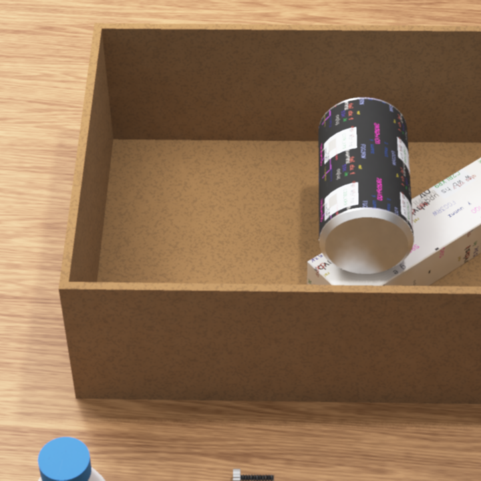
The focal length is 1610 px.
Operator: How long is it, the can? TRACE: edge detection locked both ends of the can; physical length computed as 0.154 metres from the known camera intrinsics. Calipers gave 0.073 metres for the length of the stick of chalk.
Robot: 0.154 metres.
